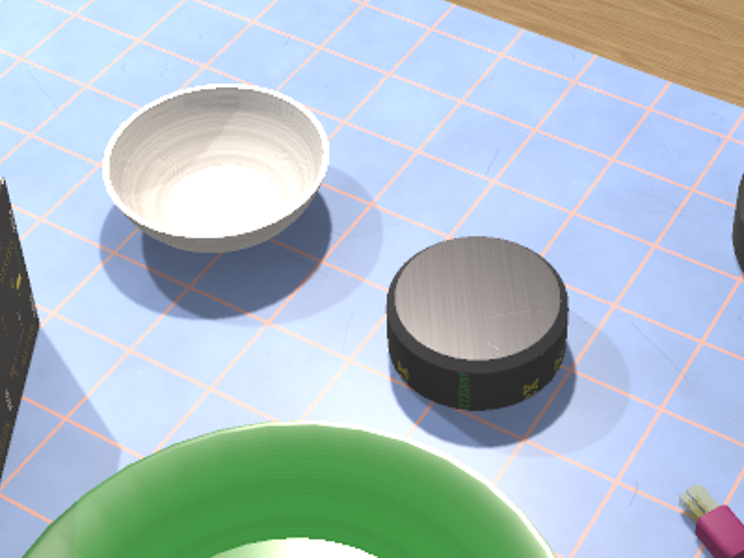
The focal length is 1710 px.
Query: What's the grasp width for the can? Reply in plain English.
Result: Close to 3.2 inches.
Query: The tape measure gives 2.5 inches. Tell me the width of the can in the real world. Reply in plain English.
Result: 2.5 inches
